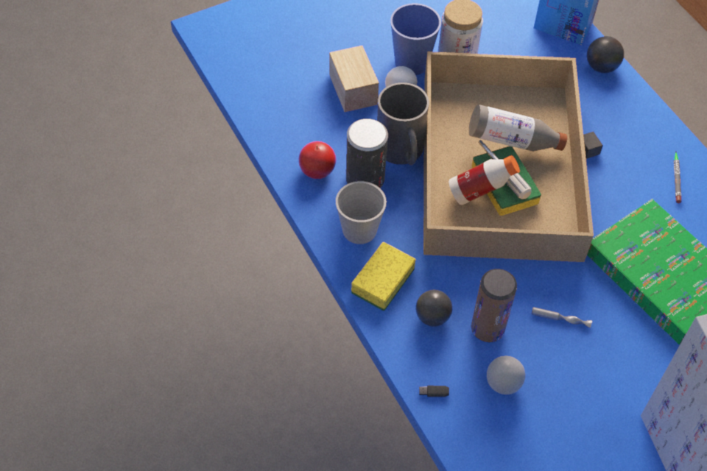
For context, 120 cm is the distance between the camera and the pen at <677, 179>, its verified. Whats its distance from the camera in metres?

Using the given value, 1.2 m.

